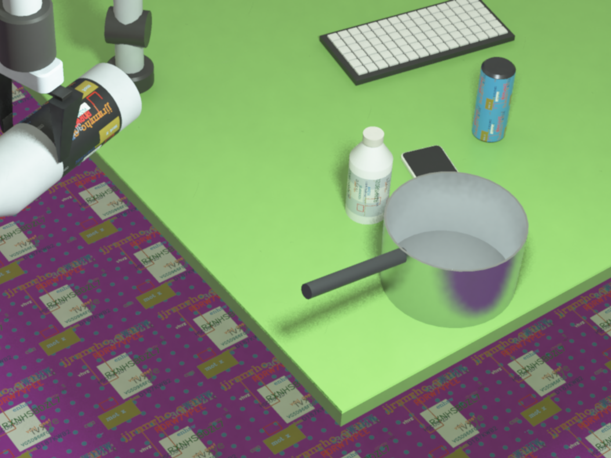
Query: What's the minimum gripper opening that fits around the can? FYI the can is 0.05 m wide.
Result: 0.05 m
